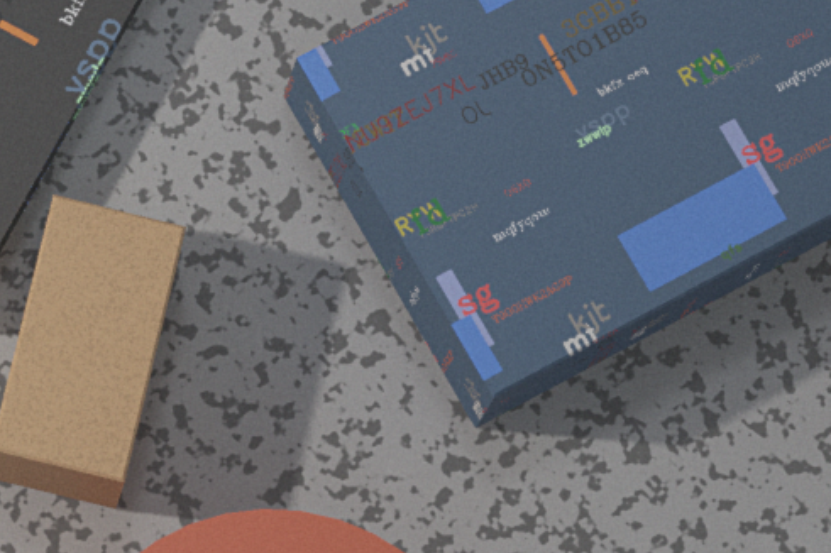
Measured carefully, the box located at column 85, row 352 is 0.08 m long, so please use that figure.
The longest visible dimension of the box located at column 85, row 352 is 0.08 m.
